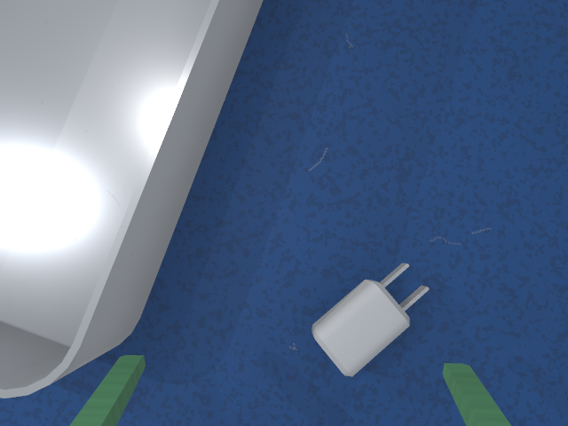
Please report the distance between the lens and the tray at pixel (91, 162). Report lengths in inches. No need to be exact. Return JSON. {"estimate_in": 7}
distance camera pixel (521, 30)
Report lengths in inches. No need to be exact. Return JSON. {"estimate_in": 7}
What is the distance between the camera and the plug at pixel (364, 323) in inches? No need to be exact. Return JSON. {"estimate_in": 6}
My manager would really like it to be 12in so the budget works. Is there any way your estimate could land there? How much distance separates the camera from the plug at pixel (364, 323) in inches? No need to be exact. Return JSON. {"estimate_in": 6}
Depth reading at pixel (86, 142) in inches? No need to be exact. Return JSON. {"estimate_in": 7}
